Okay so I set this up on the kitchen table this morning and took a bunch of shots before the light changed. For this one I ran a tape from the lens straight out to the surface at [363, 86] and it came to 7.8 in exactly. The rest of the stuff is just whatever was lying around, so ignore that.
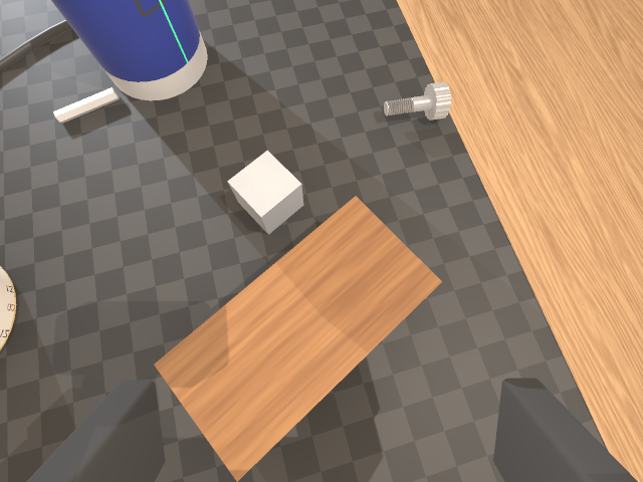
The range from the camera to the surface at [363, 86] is 7.8 in.
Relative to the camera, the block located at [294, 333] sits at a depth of 4.7 in.
